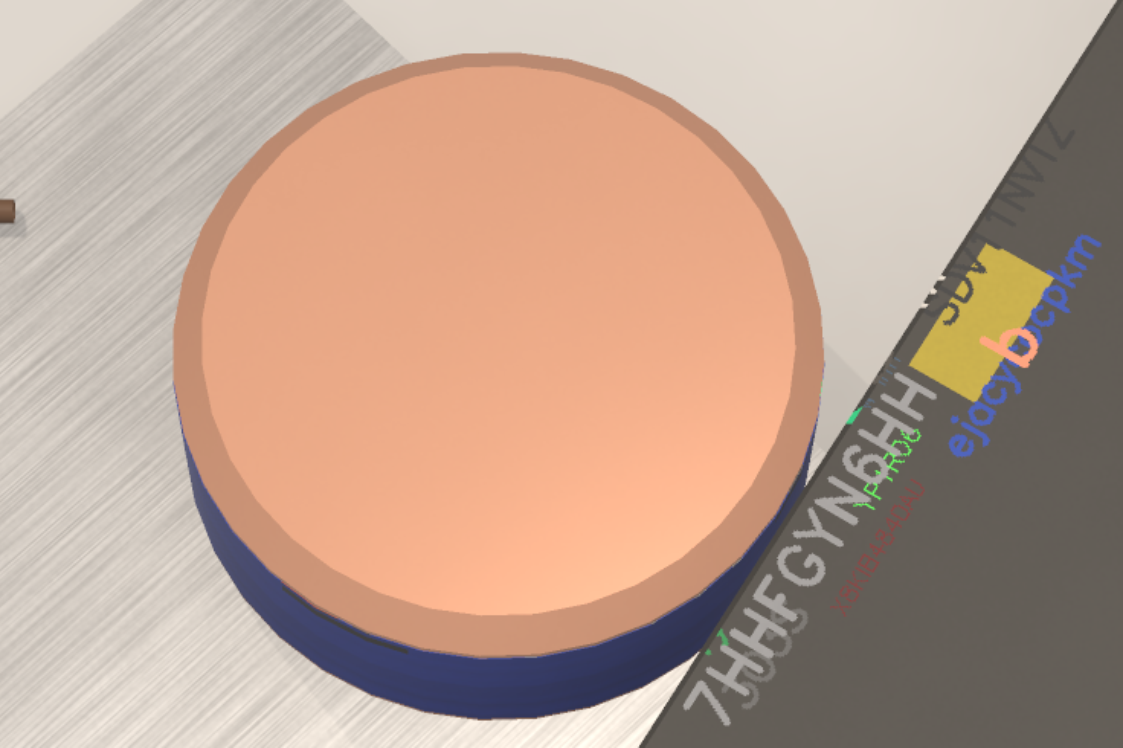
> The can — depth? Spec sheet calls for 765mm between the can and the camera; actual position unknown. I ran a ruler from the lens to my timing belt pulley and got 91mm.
That's 566mm.
